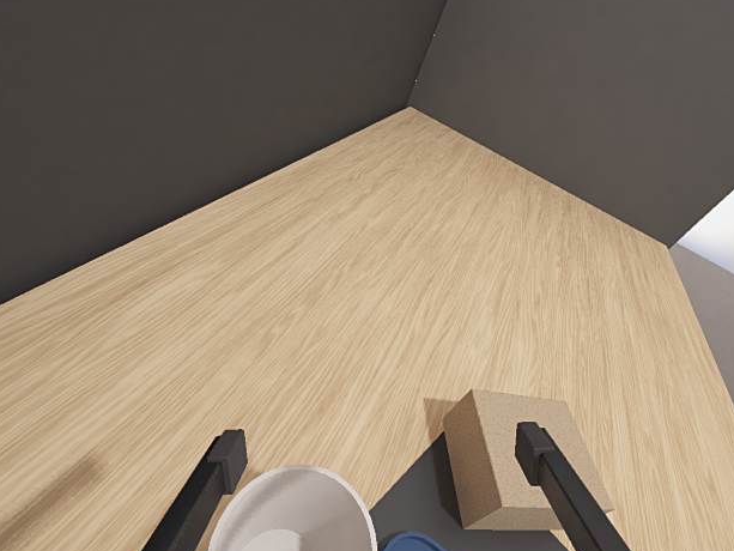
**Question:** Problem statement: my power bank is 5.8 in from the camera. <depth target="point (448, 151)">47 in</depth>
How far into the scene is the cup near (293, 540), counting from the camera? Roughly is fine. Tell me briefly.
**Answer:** Relative to the camera, the cup near (293, 540) sits at a depth of 13 in.

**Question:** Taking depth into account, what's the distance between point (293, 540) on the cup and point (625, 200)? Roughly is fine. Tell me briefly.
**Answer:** A straight line from point (293, 540) on the cup to point (625, 200) would be 55 in long.

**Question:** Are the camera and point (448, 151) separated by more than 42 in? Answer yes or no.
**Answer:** yes

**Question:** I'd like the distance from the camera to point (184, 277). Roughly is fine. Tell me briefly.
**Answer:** Point (184, 277) is at a depth of 20 in.

